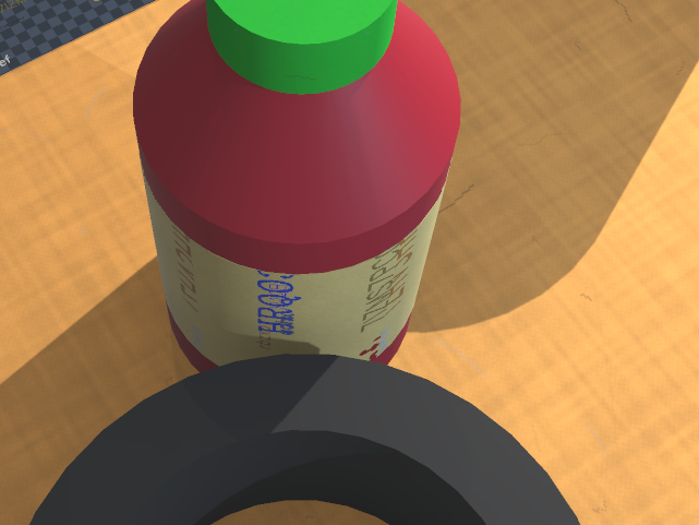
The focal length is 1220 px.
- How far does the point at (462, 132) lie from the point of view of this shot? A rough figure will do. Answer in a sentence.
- The depth at the point at (462, 132) is 31 centimetres.
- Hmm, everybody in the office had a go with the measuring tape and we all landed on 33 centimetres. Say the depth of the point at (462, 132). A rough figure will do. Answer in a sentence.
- The z-distance from the camera to the point at (462, 132) is 33 centimetres.
